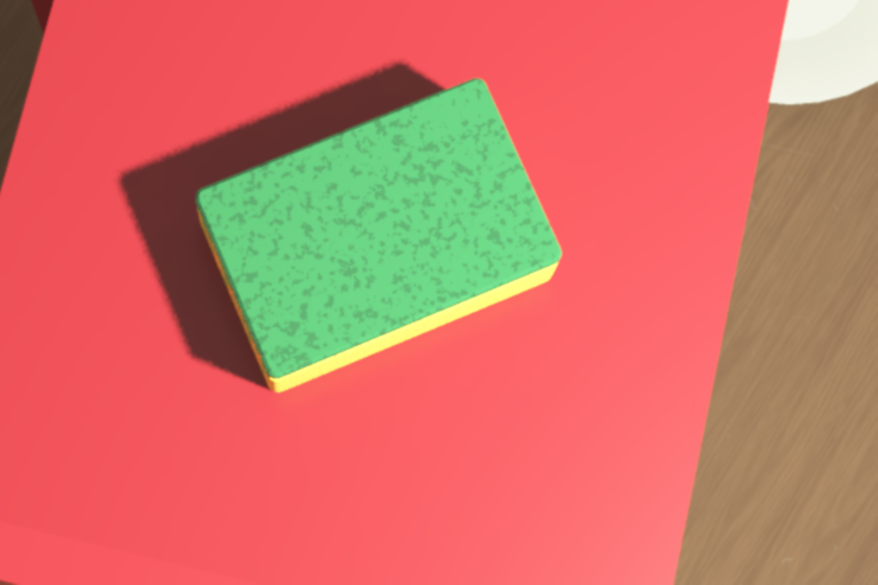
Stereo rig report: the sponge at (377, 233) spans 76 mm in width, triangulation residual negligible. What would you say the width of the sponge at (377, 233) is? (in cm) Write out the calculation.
Actual size = 7.6 cm (your figure)
There's nothing to calculate: the width is 7.6 cm.
